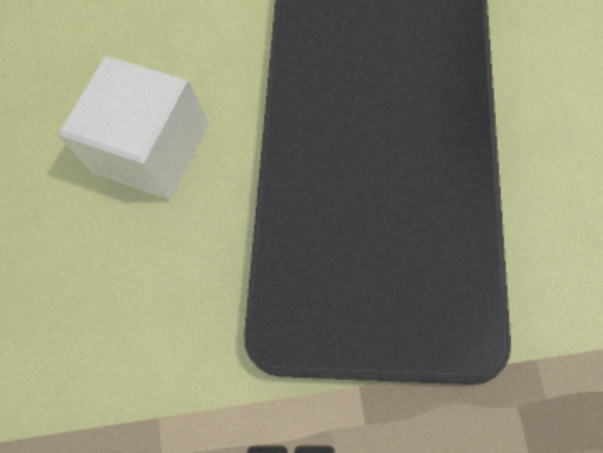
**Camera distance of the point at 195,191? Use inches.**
Roughly 9.4 inches from the viewpoint.

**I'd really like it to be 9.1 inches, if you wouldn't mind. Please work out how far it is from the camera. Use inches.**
The depth is 9.4 inches.

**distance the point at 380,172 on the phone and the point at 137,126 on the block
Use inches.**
Roughly 3.1 inches in a straight line.

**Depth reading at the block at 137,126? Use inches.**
Roughly 8.4 inches from the viewpoint.

